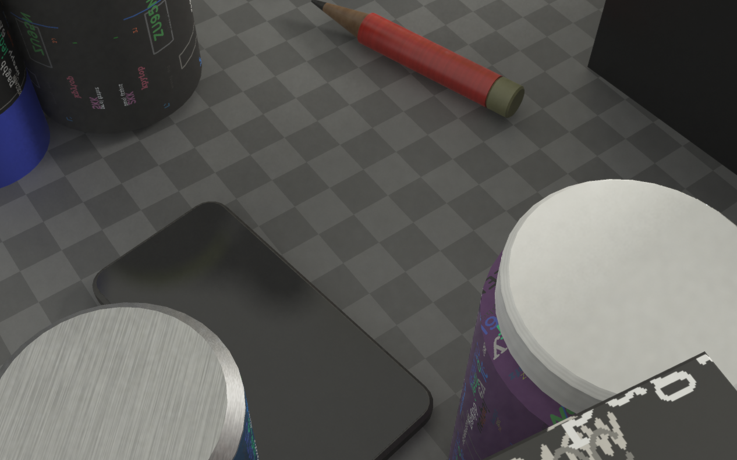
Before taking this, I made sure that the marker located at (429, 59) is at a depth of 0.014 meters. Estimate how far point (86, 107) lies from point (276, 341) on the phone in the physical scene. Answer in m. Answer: That's roughly 0.148 meters.
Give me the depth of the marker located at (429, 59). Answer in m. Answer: It looks closer to 0.455 meters, so I'd double-check that 0.014 meters.
